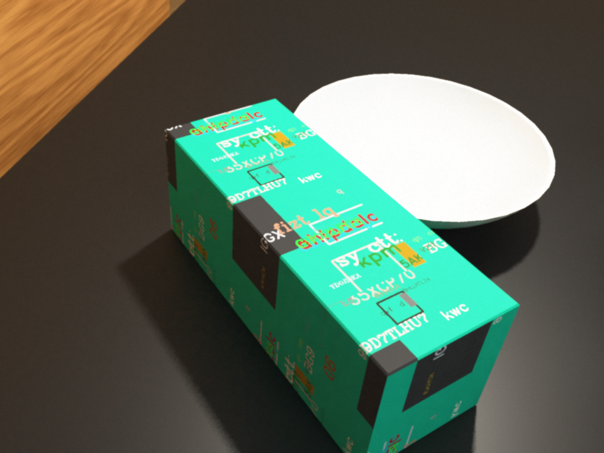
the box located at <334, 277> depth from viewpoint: 11 inches
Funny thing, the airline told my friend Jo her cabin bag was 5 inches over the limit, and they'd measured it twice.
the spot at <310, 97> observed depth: 18 inches
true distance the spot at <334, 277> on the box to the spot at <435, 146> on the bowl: 9 inches
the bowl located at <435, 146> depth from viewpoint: 19 inches
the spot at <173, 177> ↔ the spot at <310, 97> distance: 5 inches
